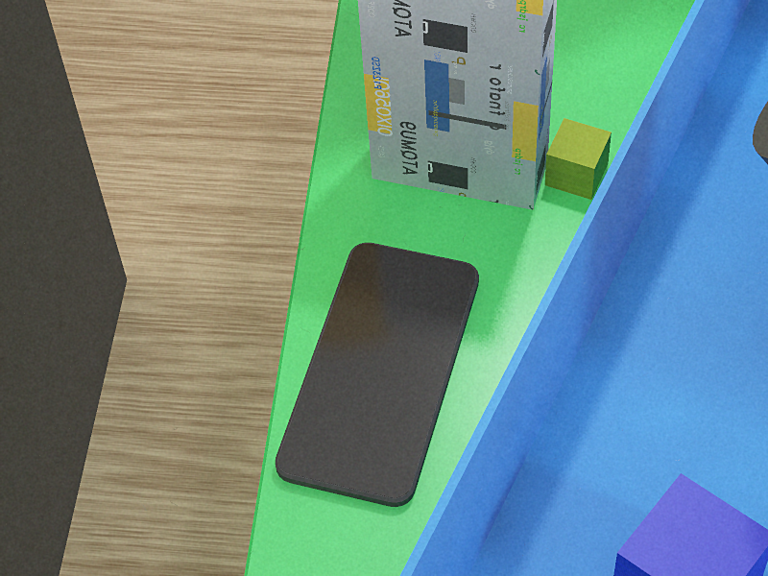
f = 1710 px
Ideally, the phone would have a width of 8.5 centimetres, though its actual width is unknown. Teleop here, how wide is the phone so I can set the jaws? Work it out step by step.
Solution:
Distance from the camera ≈ 93.1 cm
Edges: (313, 352), (445, 393)
Span in the image = √((445 - 313)² + (393 - 352)²) = 138 px
Actual span = distance from the camera × span in the image / focal length = 93.1 × 138 / 1710 = 7.5 cm
